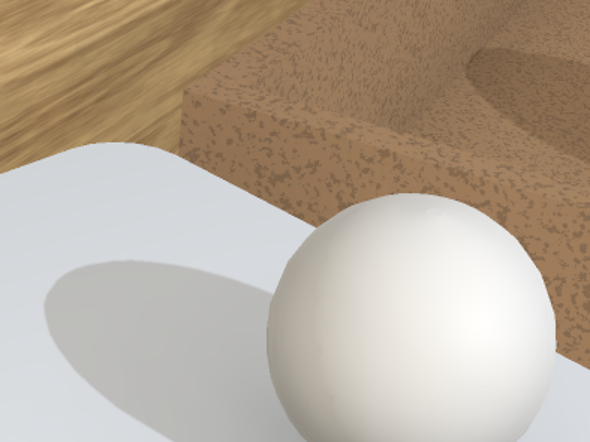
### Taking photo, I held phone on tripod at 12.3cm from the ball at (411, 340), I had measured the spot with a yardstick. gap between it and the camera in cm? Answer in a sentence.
In camera coordinates, the ball at (411, 340) has a depth of 12.3cm.

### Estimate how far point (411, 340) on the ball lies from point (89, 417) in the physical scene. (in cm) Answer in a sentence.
The straight-line distance between point (411, 340) on the ball and point (89, 417) is 4.3cm.

